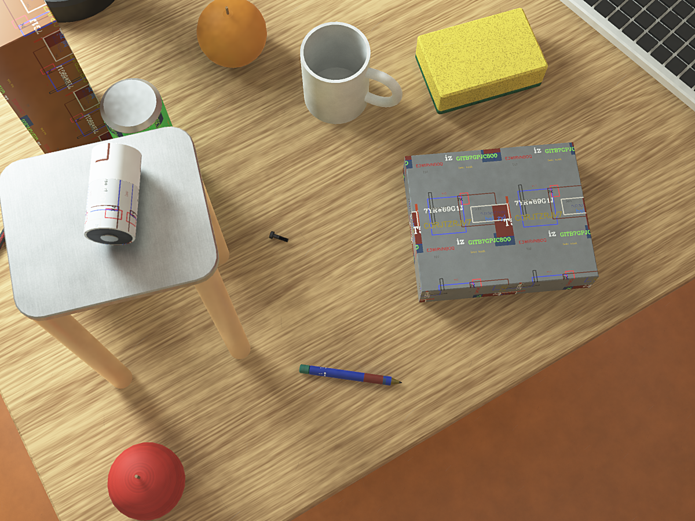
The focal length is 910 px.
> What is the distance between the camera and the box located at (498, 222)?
around 84.9 cm
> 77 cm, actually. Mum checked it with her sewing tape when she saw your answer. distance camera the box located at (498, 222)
77 cm
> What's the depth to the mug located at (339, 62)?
around 84.1 cm
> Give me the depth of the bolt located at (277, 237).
around 79.4 cm
